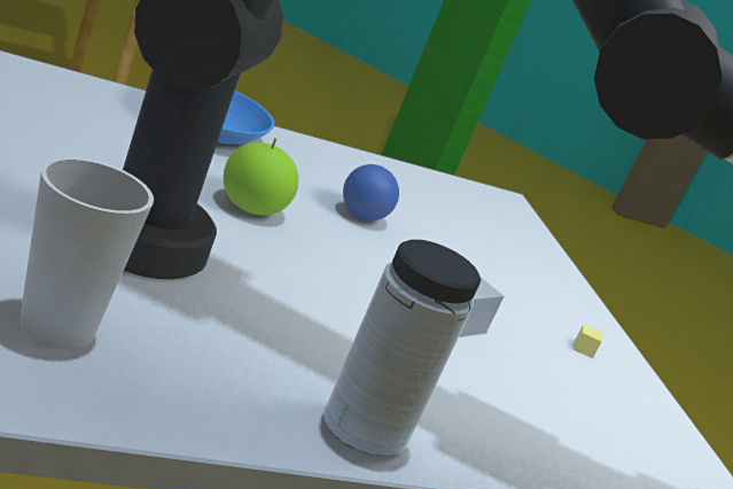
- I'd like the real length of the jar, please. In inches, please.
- 6 inches
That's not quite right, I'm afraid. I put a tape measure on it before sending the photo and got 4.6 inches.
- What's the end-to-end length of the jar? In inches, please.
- 4.6 inches
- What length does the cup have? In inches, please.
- 3.8 inches
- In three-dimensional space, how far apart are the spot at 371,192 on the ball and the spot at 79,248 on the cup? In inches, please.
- 13.1 inches
